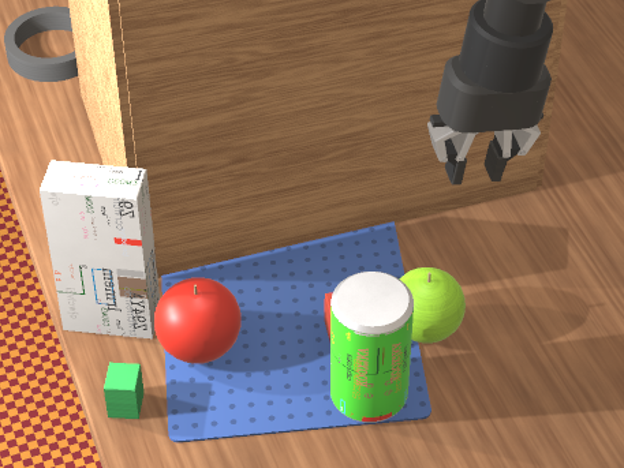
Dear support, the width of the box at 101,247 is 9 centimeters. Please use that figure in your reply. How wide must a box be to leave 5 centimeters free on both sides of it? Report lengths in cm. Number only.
19

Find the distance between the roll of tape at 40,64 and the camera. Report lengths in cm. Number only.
166

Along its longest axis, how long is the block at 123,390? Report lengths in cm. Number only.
5

